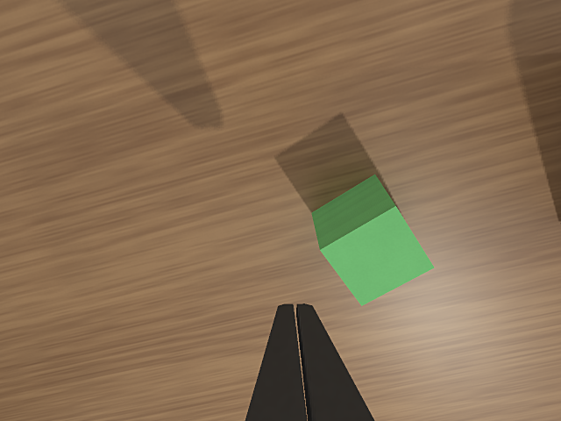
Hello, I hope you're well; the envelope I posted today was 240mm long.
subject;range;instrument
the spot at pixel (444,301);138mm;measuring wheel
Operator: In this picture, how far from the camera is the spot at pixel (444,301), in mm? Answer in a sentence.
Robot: The camera is separated from the spot at pixel (444,301) by 138mm.
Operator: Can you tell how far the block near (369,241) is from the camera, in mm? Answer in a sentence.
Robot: In camera coordinates, the block near (369,241) has a depth of 104mm.
